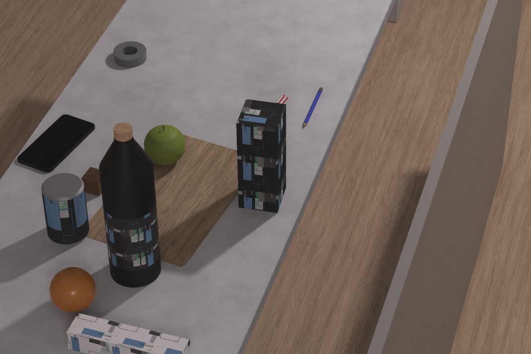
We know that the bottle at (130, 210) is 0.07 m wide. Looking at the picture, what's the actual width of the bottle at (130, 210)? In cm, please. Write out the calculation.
Real size ~ 7.0 cm (as stated)
There's nothing to calculate: the width is 7.0 cm.
